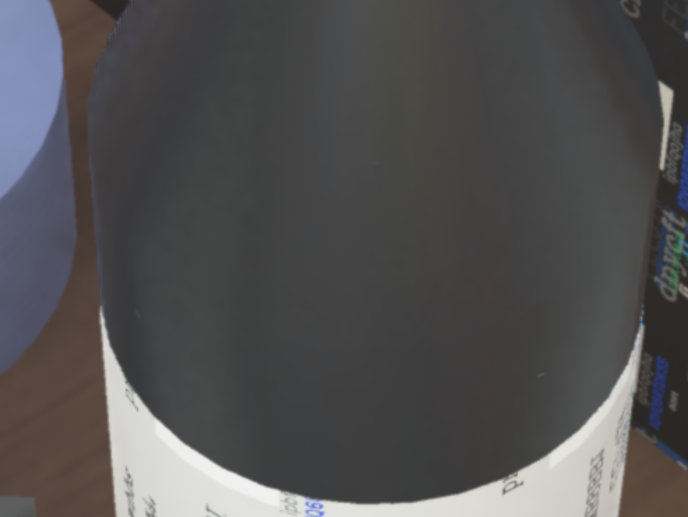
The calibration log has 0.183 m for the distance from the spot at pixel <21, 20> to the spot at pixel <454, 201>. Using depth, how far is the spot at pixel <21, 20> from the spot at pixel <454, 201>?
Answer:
0.183 m
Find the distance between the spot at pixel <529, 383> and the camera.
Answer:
It's 0.345 m away.
